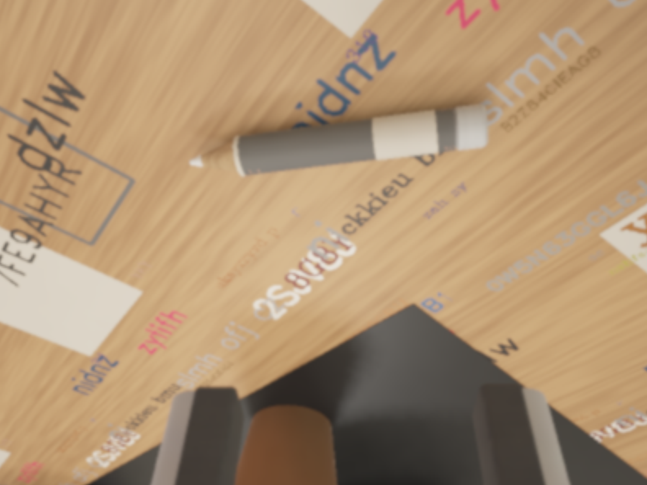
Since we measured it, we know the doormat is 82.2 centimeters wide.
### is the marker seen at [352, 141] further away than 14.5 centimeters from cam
Yep.

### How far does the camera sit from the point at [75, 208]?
~24 centimeters.

